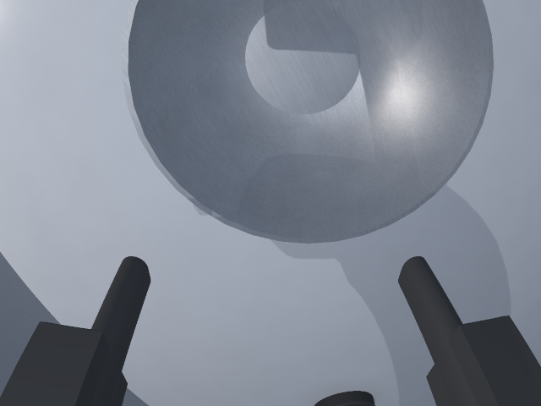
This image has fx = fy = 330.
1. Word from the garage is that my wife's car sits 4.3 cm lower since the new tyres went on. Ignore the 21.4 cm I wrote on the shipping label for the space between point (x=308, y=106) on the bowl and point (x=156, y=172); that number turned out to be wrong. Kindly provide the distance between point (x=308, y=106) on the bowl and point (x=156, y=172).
11.2 cm
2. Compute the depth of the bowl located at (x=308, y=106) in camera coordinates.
20.2 cm
